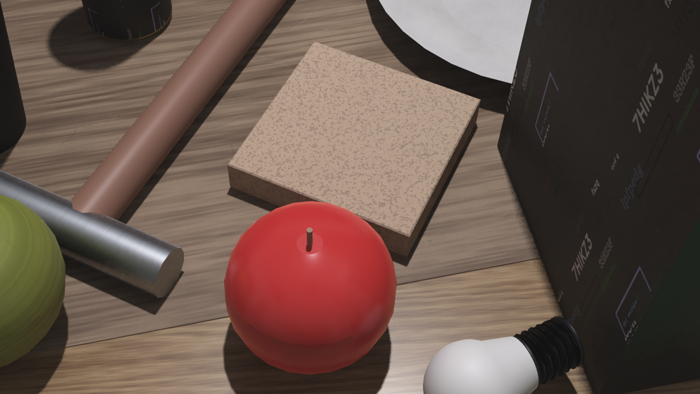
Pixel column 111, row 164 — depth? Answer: 48.2 centimetres
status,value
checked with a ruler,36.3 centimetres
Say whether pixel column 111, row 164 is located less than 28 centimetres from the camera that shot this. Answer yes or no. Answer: no
